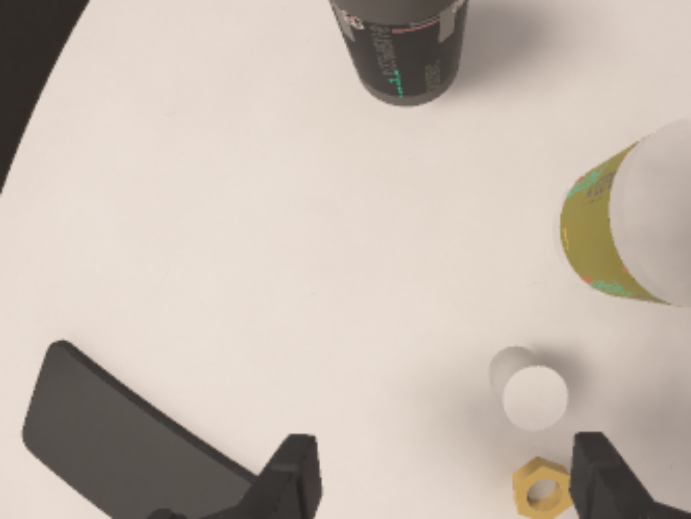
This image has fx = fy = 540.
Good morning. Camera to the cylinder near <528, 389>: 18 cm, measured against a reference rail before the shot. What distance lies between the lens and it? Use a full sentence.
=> The z-distance from the camera to the cylinder near <528, 389> is 18 cm.
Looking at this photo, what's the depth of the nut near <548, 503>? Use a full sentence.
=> The nut near <548, 503> is at a depth of 21.9 cm.
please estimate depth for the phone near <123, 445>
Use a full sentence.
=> The phone near <123, 445> sits 25.2 cm from the camera.
